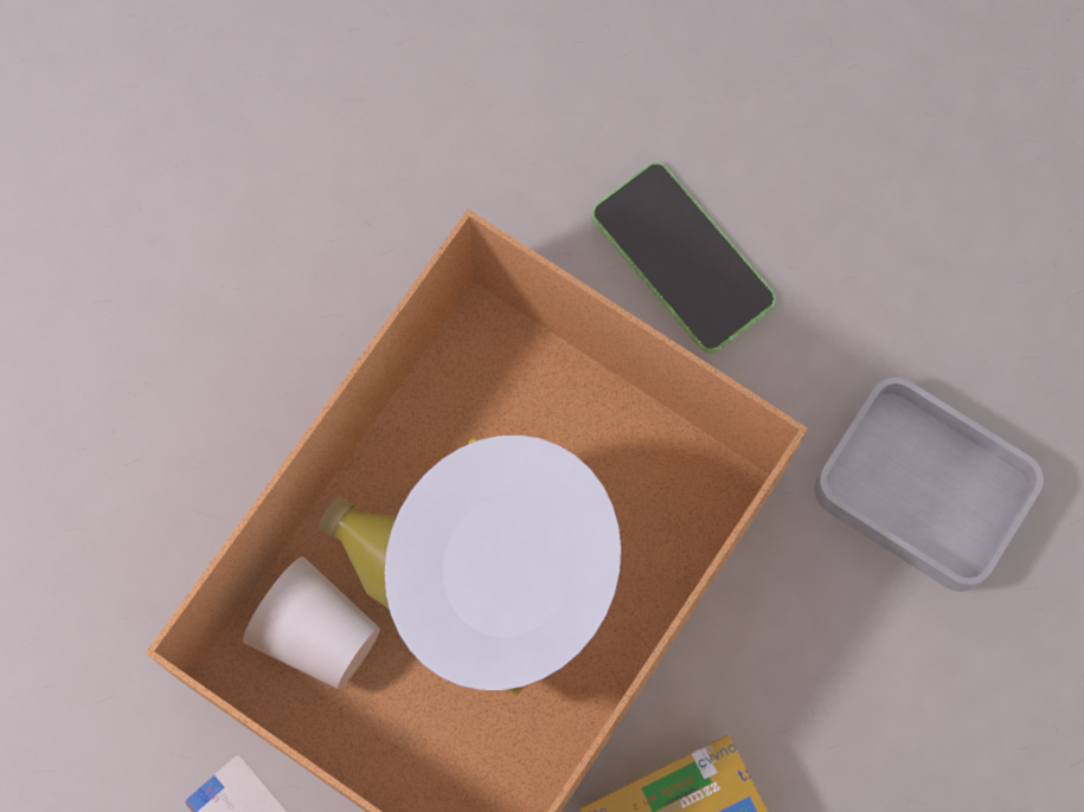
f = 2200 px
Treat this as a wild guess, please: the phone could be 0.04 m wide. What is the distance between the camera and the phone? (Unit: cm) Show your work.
True span: about 7.6 cm
Edges: (648, 286), (717, 228)
Span in the image = sqrt((717 - 648)^2 + (286 - 228)^2) = 90 px
Distance from the camera = focal length * true span / span in the image = 2200 * 7.6 / 90 = 185.8 cm
